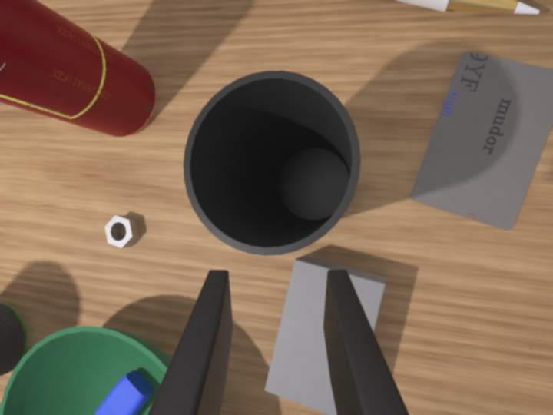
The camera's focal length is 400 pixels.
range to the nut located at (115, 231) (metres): 0.273
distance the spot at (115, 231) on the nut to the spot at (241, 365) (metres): 0.122
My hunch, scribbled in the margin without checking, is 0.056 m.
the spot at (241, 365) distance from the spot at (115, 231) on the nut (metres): 0.122
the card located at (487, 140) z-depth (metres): 0.214
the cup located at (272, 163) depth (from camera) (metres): 0.227
